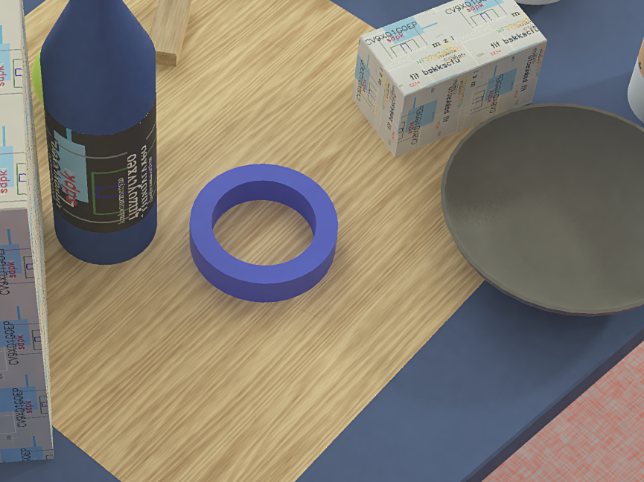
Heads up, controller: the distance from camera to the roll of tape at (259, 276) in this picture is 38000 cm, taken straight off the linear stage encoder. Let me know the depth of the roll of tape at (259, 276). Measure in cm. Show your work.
38000 cm can't be right, so I'll go by the picture.
Actual size ≈ 10.5 cm
Edges: (190, 230), (336, 236)
Size in the image = √((336 − 190)² + (236 − 230)²) = 146 px
Focal length ≈ 1780 px
Depth = focal length × actual size ÷ size in the image = 1780 × 10.5 ÷ 146 = 128.0 cm
